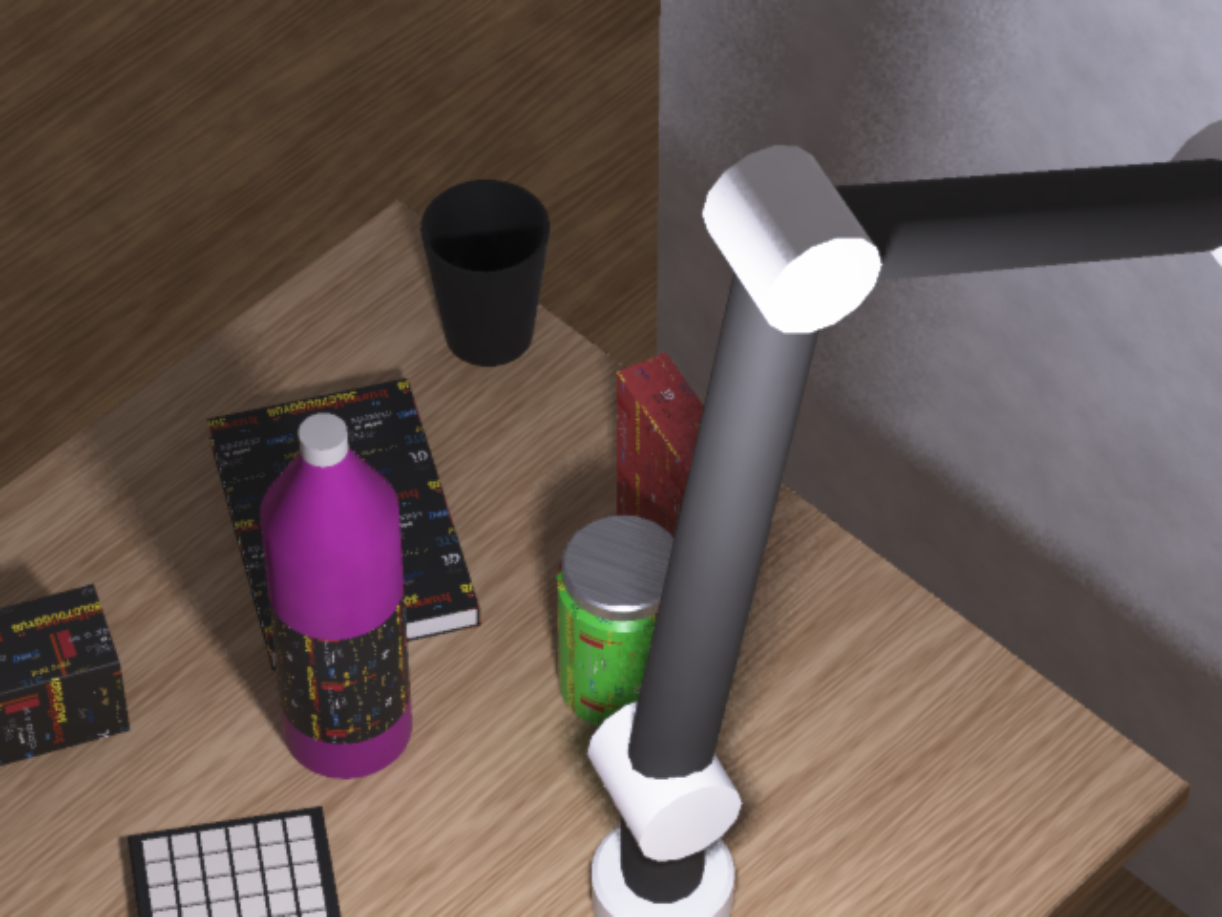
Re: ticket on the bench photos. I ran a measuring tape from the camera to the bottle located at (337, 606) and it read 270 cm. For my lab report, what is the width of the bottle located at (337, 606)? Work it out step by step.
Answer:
Distance from the camera = 270.0 cm, as given
Edges: (270, 601), (404, 590)
Apparent size = √((404 - 270)² + (601 - 590)²) = 134 px
Focal length ≈ 4250 px
Physical size = distance from the camera × apparent size / focal length = 270.0 × 134 / 4250 = 8.5 cm
